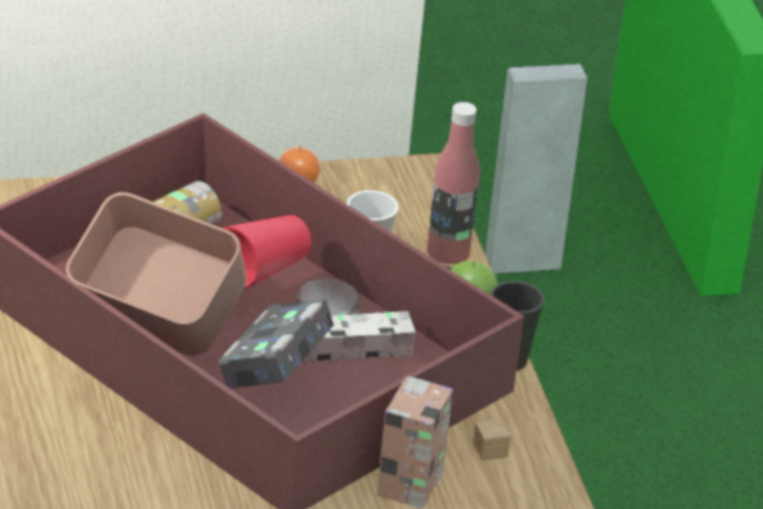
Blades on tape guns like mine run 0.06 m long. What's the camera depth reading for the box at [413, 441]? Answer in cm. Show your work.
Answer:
True size: about 15.2 cm
Edge pixels: (407, 503), (421, 381)
Size in pixels = sqrt((421 - 407)^2 + (503 - 381)^2) = 123 px
Focal length: about 3290 px
Distance = focal length * true size / size in pixels = 3290 * 15.2 / 123 = 406.6 cm
